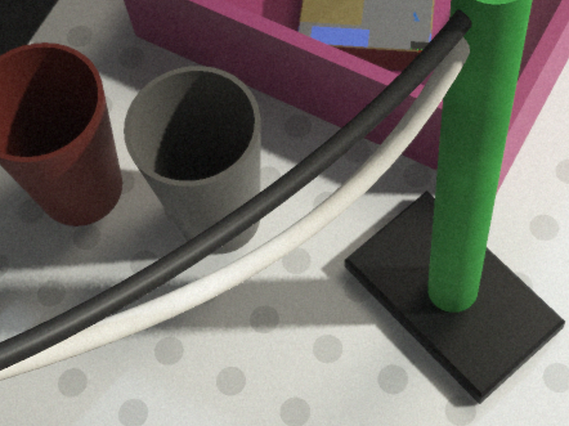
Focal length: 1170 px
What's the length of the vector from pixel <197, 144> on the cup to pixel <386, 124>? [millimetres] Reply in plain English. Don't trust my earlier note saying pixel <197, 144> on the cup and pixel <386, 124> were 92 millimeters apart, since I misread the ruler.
Around 113 millimeters, point to point.
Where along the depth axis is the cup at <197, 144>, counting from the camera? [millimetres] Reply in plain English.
Roughly 687 millimeters from the viewpoint.
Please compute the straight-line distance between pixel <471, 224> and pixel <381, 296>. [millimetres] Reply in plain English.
Close to 128 millimeters.
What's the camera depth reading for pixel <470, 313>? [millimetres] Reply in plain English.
I'd say 662 millimeters.
